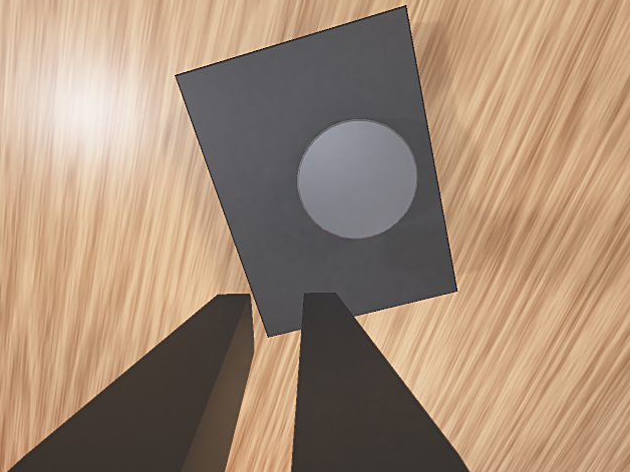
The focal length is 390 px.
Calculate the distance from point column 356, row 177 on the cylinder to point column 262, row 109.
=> 4.9 centimetres.
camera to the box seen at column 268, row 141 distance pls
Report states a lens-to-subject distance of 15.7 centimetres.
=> 15.7 centimetres.
